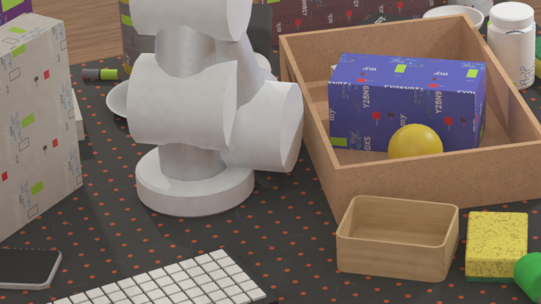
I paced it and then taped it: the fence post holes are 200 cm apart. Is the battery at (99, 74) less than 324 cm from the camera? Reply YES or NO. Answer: YES
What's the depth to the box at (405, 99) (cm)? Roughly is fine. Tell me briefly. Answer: Close to 221 cm.
